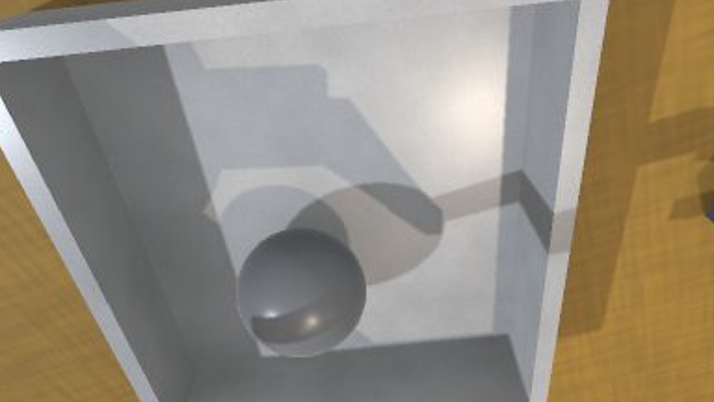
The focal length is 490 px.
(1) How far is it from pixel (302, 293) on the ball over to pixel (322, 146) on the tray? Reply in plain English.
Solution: In the real scene, pixel (302, 293) on the ball and pixel (322, 146) on the tray are separated by 49mm, point to point.
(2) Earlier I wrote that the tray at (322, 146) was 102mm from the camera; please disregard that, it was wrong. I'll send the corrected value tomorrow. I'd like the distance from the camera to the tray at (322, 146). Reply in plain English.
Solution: The camera is separated from the tray at (322, 146) by 162mm.
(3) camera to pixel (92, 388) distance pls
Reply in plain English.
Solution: The range from the camera to pixel (92, 388) is 220mm.
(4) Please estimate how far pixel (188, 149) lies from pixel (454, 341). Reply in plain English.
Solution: The direct distance between pixel (188, 149) and pixel (454, 341) works out to 129mm.
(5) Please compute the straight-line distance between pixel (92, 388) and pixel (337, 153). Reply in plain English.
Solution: The direct distance between pixel (92, 388) and pixel (337, 153) works out to 161mm.
